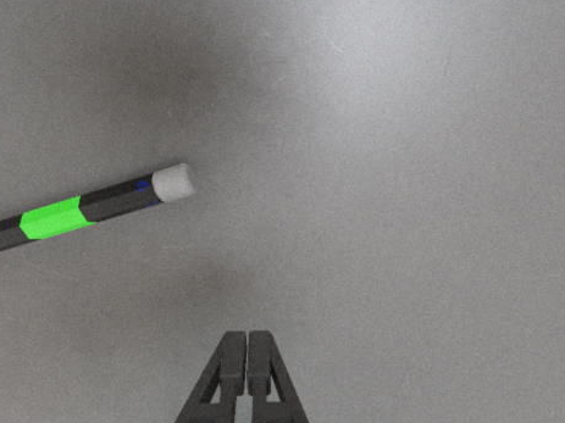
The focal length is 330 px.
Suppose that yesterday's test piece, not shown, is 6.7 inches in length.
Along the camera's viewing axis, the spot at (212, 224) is 5 inches out.
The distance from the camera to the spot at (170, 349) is 6 inches.
